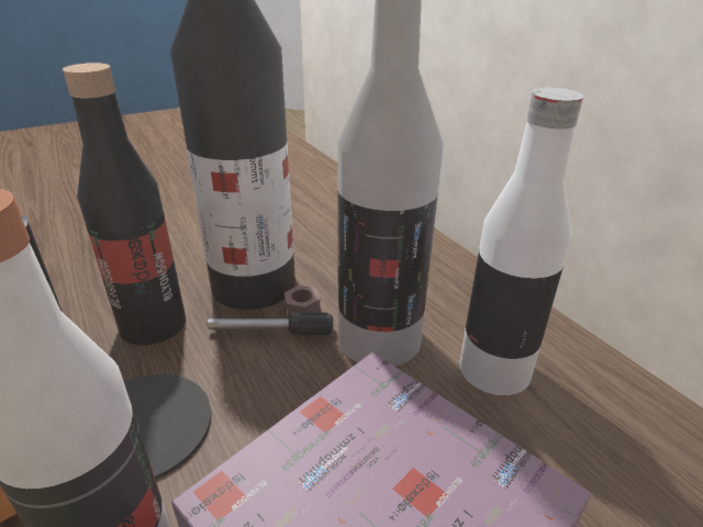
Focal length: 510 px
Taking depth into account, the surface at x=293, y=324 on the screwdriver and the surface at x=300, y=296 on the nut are 5.2 cm apart.
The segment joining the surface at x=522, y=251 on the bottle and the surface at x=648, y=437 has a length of 17.8 cm.
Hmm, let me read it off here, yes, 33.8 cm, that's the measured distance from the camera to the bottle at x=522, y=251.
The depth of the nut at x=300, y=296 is 50.4 cm.
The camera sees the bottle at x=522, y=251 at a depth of 33.8 cm.
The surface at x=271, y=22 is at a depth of 319.3 cm.
